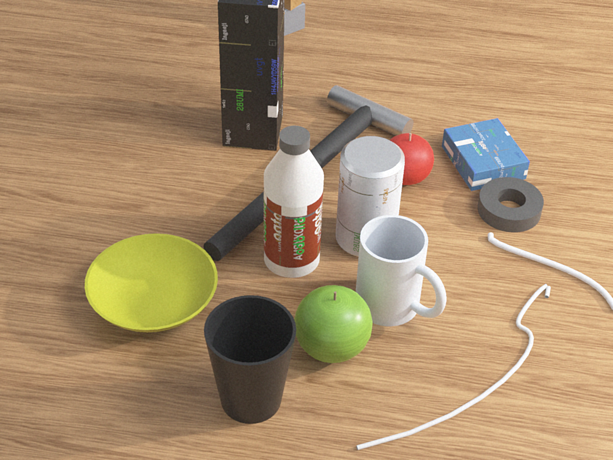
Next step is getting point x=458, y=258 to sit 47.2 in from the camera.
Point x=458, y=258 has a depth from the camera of 47.5 in.
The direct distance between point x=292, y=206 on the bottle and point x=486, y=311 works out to 9.1 in.
